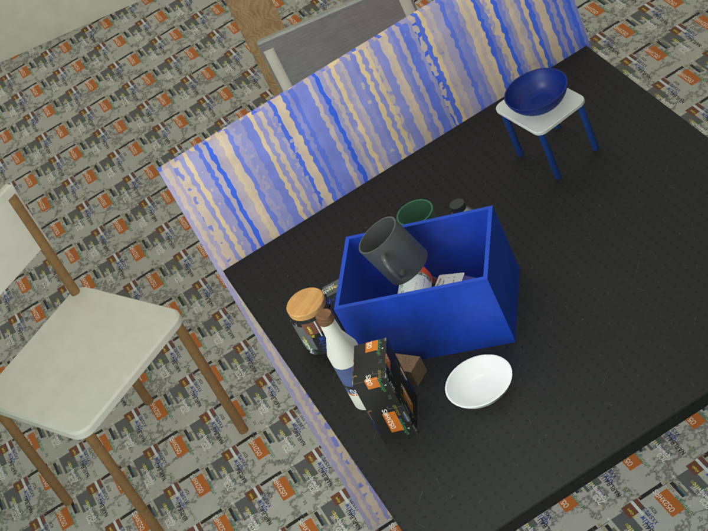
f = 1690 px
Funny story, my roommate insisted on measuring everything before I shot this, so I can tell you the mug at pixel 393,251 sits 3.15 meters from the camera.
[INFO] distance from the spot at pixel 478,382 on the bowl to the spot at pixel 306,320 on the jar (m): 0.37
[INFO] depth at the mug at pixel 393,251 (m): 3.15
